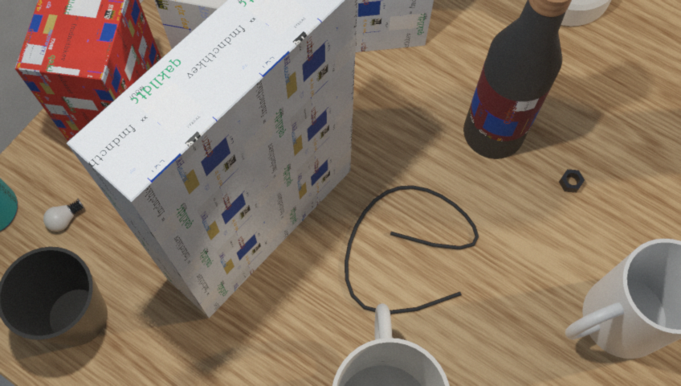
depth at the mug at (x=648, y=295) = 700 millimetres
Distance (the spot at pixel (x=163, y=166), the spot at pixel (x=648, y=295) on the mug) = 471 millimetres
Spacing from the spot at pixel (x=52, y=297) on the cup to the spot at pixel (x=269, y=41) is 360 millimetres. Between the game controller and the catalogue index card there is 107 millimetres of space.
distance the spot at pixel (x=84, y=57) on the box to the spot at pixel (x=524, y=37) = 343 millimetres
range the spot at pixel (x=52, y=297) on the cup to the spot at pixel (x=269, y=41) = 360 millimetres
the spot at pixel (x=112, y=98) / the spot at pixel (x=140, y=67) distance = 70 millimetres
